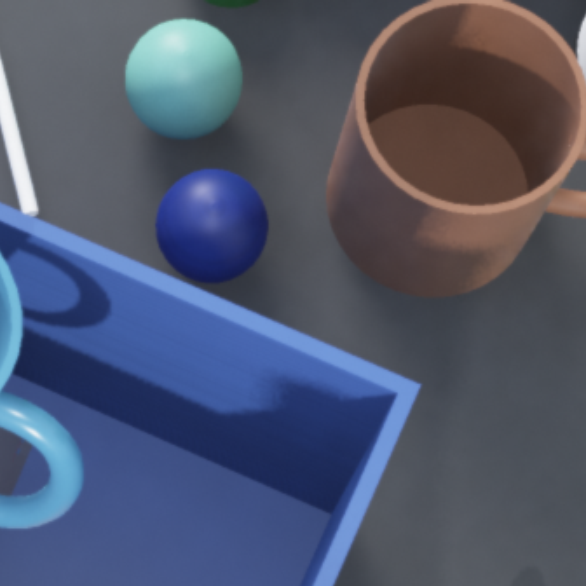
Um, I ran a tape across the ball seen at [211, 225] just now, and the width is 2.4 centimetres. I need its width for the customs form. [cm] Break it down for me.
True size ≈ 2.4 cm (from the question)
So the width is 2.4 cm.
